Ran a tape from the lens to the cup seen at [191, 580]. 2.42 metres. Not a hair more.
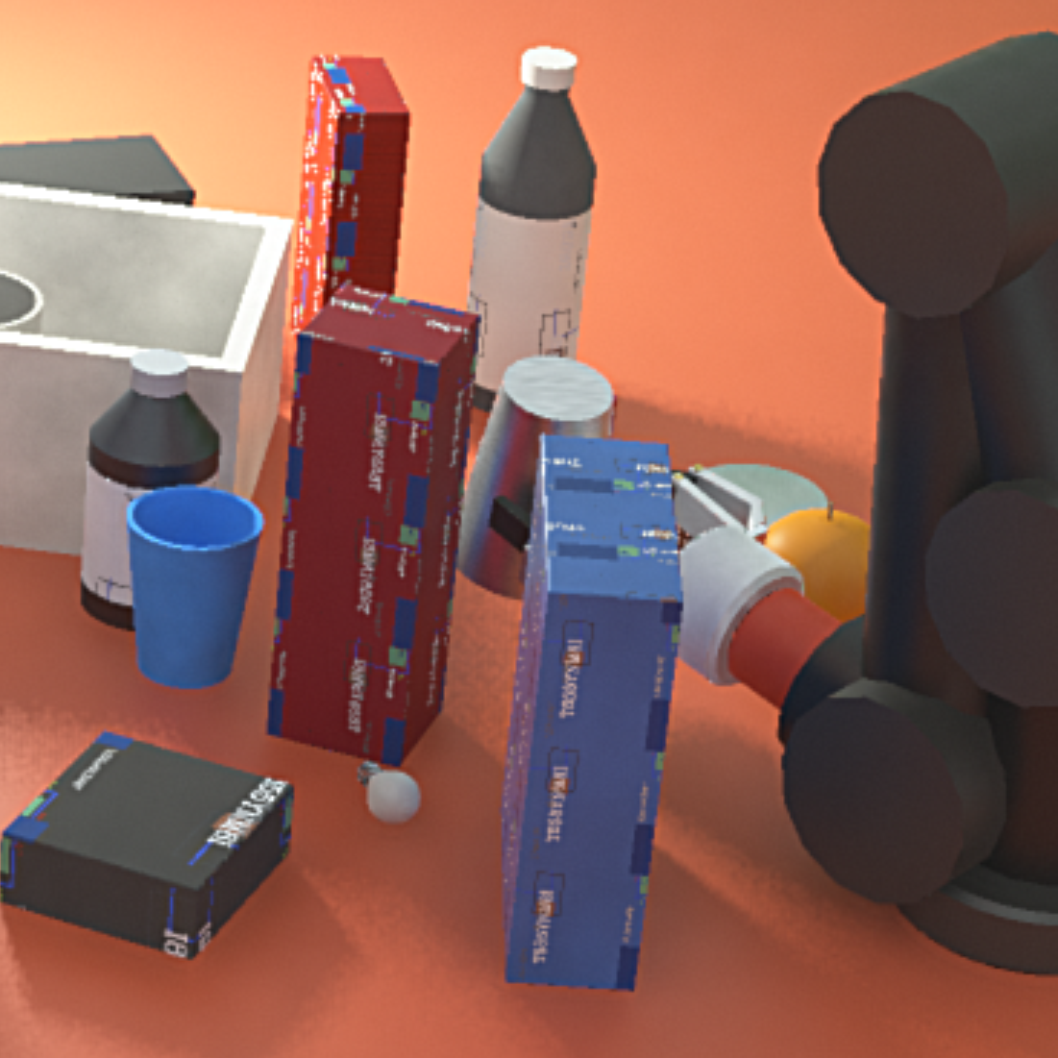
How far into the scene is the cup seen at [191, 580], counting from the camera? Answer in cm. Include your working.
Depth ≈ 242.0 cm (given)
No estimate is needed, so the answer is 242.0 cm.
